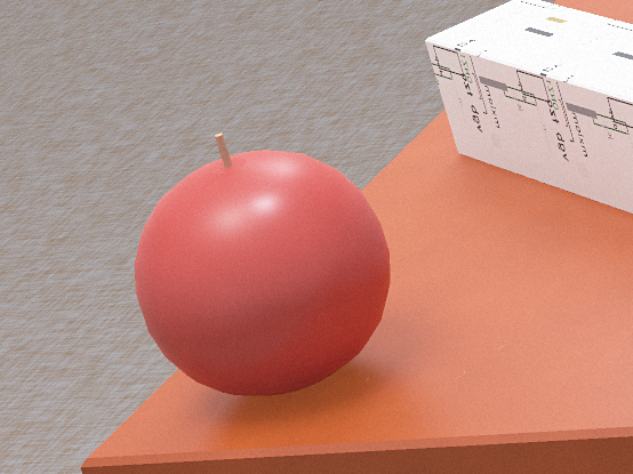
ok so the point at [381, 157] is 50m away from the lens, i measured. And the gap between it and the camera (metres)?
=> Roughly 3.646m. The 50m figure must have the wrong number or unit.
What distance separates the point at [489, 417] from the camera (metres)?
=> 1.012m
